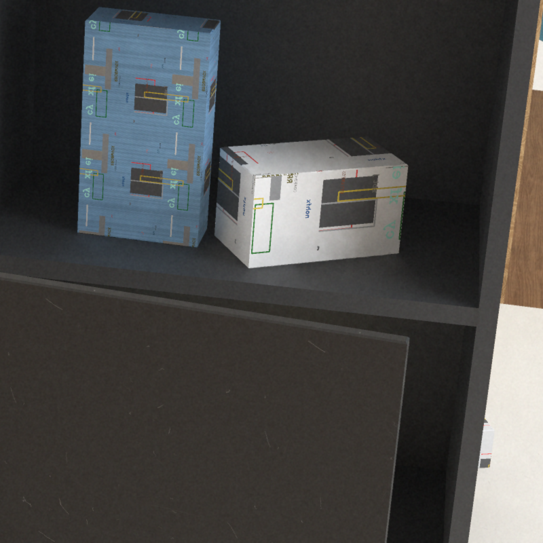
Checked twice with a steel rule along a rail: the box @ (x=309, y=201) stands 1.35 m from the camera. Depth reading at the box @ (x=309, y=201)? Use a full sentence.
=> The z-distance from the camera to the box @ (x=309, y=201) is 1.35 m.
